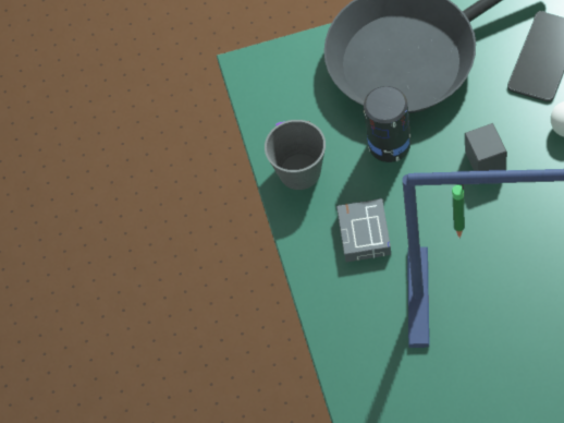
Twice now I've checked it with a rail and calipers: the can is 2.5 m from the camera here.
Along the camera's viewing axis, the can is 2.5 m out.
